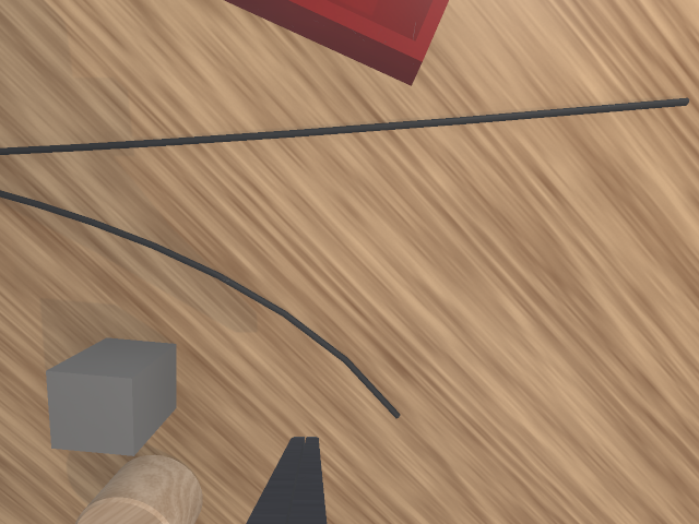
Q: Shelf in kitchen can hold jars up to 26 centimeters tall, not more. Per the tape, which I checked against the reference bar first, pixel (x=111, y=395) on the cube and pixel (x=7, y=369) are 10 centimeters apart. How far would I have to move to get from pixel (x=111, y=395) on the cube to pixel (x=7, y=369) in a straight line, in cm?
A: 10
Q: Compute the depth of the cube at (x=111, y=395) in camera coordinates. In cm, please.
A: 17
